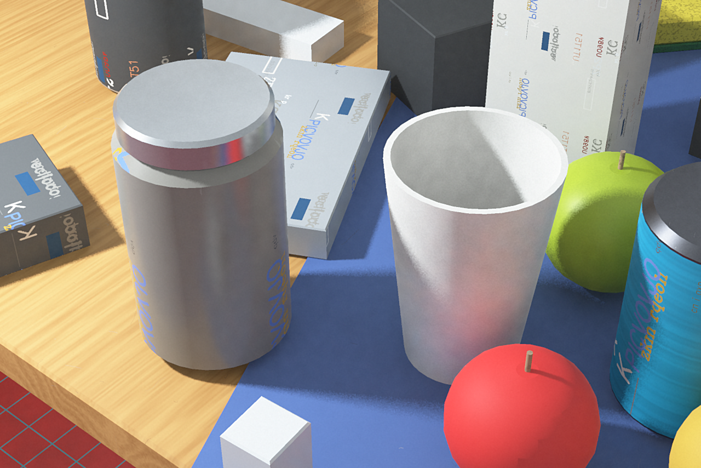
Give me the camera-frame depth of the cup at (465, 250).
Approx. 0.5 meters.

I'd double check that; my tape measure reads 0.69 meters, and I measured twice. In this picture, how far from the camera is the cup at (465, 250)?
0.69 meters.

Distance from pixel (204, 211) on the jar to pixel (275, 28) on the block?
Approx. 0.44 meters.

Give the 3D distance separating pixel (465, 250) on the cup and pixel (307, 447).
Approx. 0.15 meters.

